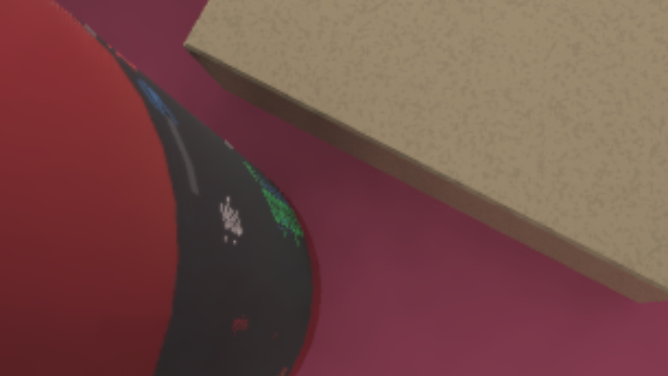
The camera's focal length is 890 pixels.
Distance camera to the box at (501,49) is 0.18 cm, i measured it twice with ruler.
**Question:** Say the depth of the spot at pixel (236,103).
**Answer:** ~0.22 m.

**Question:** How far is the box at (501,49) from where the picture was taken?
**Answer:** I think there's been a mix-up: it looks like 0.176 m, not 0.18 cm.

